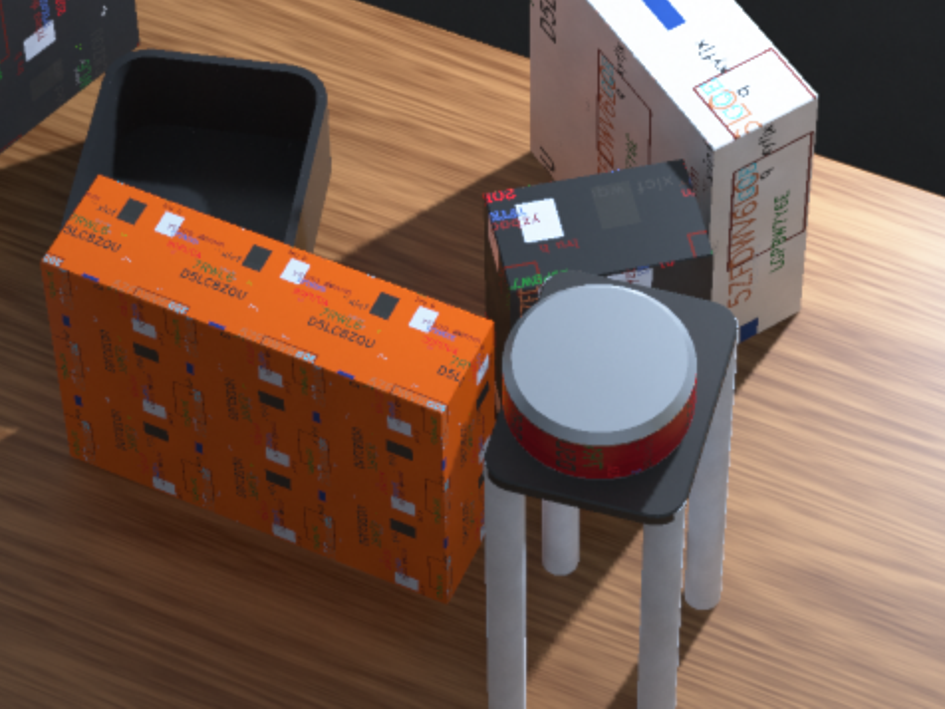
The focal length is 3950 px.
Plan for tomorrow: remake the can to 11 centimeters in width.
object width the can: 8 centimeters
